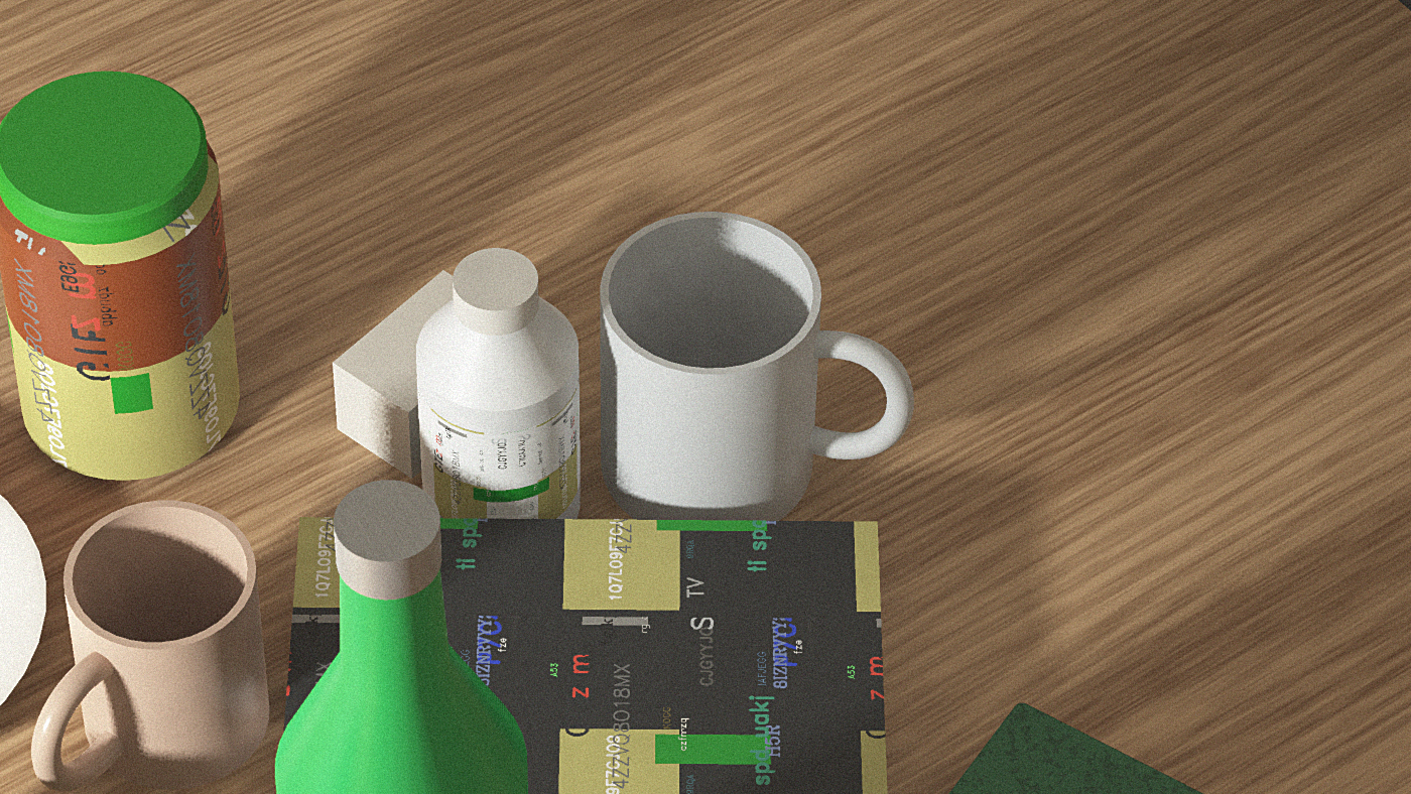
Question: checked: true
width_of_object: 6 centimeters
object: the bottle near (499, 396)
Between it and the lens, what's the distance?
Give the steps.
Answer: True size = 6.0 cm (your figure)
Opposite edges: (417, 384), (579, 382)
Apparent size = sqrt((579 - 417)**2 + (384 - 382)**2) = 162 px
Focal length ~ 4450 px
Depth = focal length * true size / apparent size = 4450 * 6.0 / 162 = 164.8 cm
